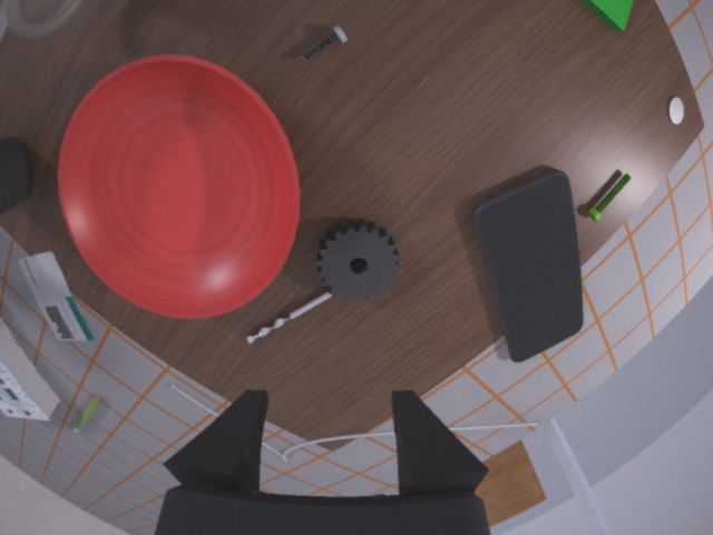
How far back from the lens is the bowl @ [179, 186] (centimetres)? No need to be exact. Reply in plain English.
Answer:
It's about 18cm away.
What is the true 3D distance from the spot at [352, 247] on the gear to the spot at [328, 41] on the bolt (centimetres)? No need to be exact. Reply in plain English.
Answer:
Just about 11cm.
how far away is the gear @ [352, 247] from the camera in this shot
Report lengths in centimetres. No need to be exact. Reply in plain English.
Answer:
19cm from the camera.
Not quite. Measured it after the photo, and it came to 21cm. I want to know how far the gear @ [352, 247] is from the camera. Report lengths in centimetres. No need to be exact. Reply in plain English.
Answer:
Based on your figure, 21cm.
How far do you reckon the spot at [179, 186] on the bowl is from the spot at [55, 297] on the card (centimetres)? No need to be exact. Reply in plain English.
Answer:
18cm
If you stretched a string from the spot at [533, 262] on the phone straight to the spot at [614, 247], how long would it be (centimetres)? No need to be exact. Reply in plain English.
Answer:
Straight line: 10cm.
